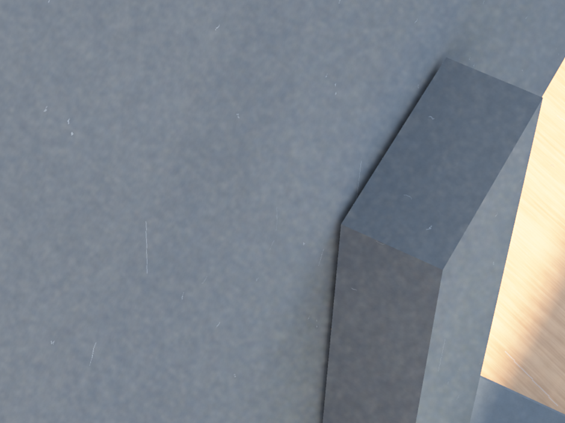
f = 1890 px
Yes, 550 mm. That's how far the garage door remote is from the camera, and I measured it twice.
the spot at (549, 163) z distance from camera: 781 mm
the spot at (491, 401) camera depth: 704 mm
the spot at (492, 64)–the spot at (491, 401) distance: 221 mm
